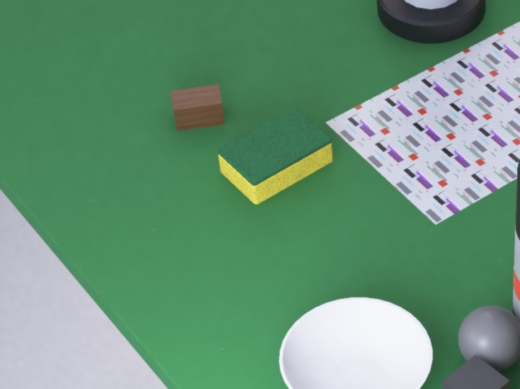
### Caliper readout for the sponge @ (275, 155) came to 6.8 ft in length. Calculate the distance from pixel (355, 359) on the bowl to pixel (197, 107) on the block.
Around 1.3 ft.

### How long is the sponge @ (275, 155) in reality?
About 0.4 ft, going by the photo. Is 6.8 ft a typo?

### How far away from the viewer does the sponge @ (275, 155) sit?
Roughly 6.4 ft from the viewpoint.

